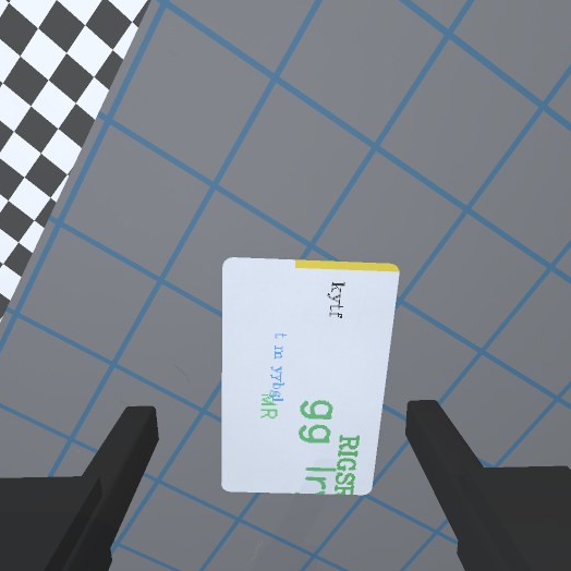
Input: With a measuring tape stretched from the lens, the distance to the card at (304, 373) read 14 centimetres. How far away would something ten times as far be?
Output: 140 centimetres.
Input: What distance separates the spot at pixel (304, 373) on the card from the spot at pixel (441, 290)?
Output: Roughly 5.1 centimetres.
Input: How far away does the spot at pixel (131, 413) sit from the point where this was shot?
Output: Roughly 10 centimetres.
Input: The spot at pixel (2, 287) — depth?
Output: Roughly 13.1 centimetres.
